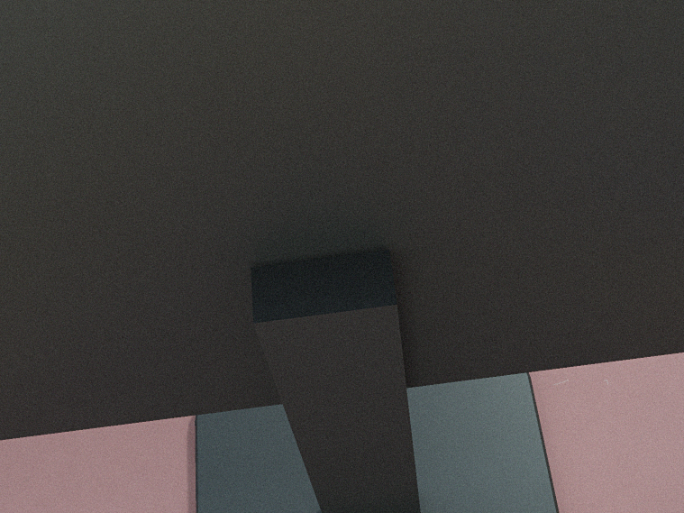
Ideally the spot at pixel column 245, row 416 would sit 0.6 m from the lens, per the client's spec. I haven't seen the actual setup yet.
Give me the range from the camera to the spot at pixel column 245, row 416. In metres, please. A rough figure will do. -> 0.67 m
